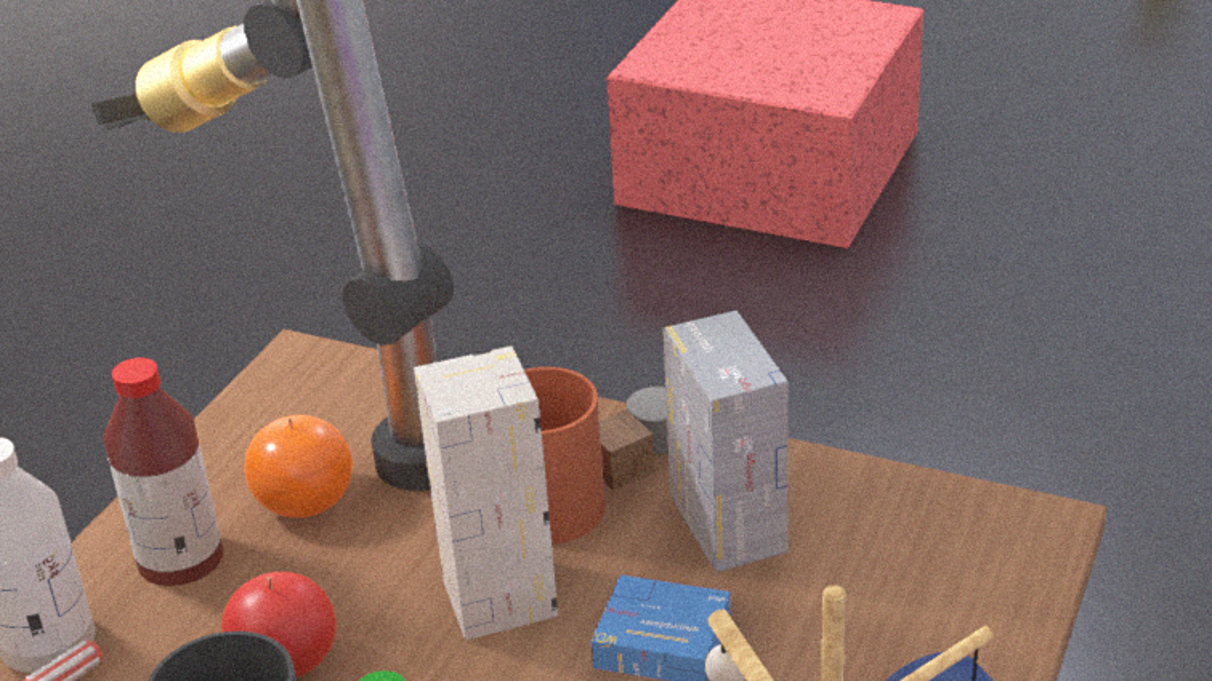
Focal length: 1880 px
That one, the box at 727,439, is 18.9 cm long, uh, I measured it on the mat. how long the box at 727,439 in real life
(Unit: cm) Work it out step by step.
Physical size ≈ 18.9 cm (as stated)
Answer: 18.9 cm
